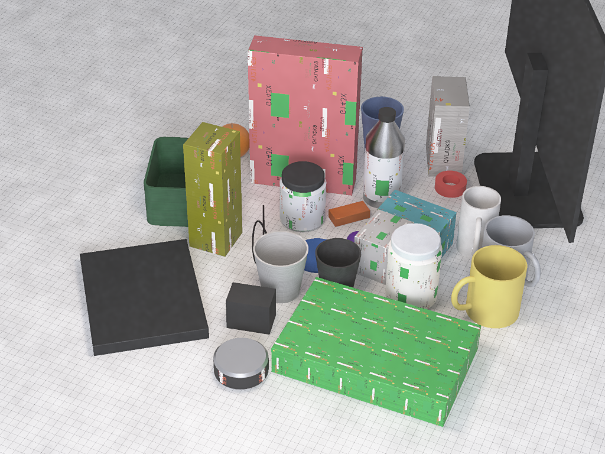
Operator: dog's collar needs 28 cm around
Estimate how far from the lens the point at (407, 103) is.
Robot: About 247 cm
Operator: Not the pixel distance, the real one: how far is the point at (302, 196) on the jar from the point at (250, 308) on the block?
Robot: About 26 cm
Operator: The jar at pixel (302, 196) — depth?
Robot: About 210 cm
